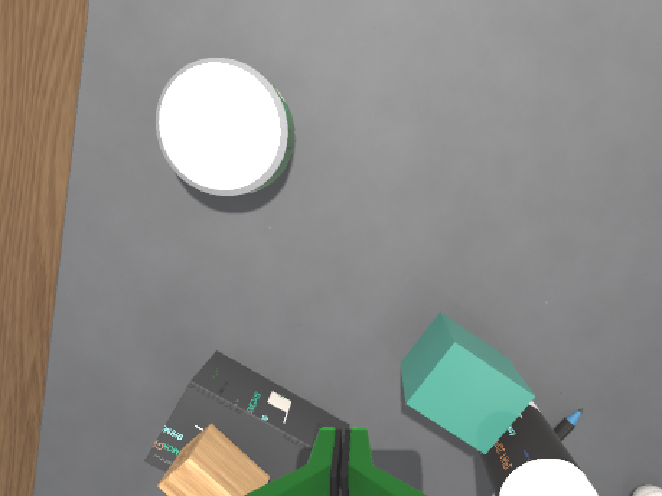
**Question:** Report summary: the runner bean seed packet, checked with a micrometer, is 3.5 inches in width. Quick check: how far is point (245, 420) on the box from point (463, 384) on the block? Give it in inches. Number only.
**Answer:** 6

